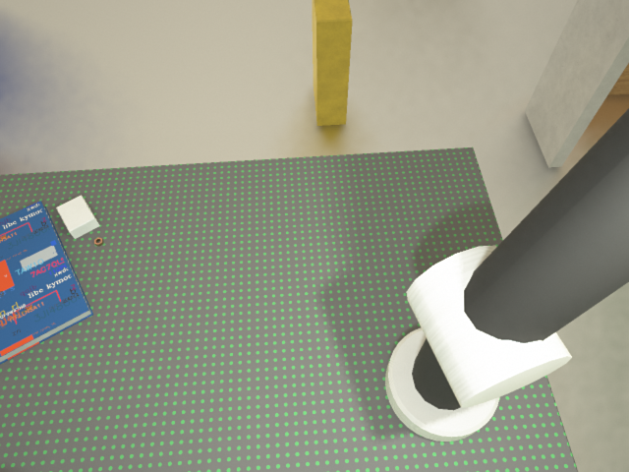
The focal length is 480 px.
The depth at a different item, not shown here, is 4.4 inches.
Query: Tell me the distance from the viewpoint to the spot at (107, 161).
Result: 67.7 inches
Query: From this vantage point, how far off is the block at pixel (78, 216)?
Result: 24.4 inches
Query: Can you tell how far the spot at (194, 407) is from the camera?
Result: 20.1 inches
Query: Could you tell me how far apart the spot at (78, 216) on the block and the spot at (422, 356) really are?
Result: 18 inches
